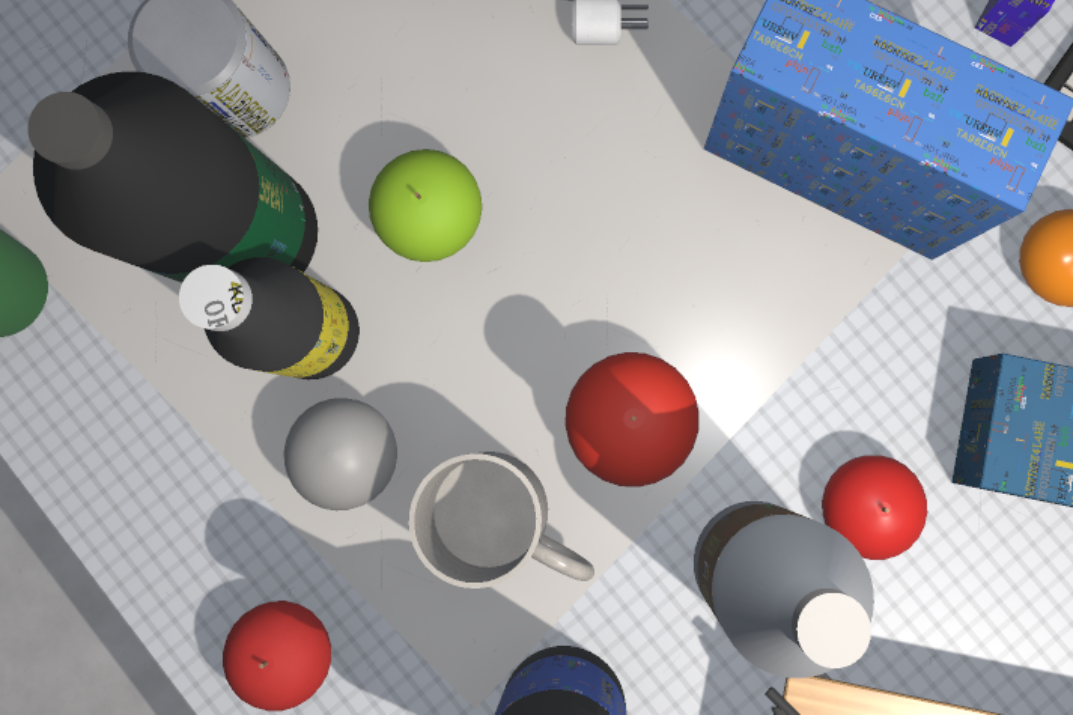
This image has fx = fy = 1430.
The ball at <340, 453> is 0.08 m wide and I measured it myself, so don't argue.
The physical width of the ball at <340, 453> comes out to 0.08 m.
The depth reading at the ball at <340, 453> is 1.02 m.
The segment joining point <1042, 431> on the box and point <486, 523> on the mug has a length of 0.42 m.
